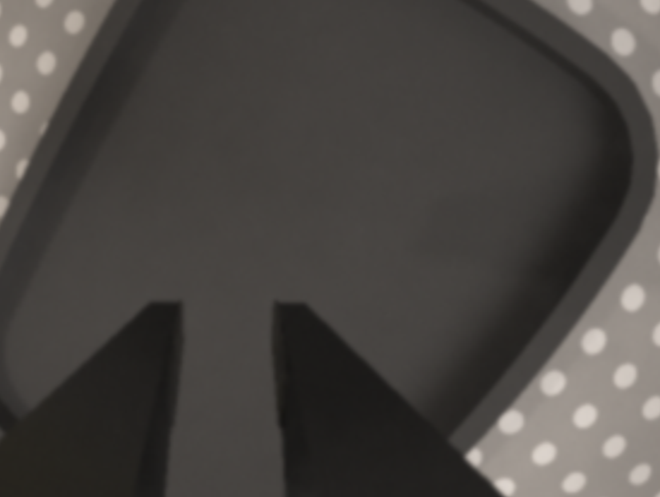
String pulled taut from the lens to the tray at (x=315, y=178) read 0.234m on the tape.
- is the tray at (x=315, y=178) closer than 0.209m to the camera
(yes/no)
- no
